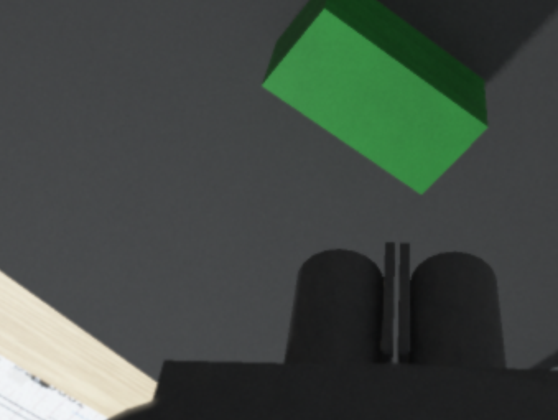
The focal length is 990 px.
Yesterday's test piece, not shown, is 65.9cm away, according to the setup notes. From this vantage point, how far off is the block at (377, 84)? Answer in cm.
34.7cm.

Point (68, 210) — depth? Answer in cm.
44.5cm.

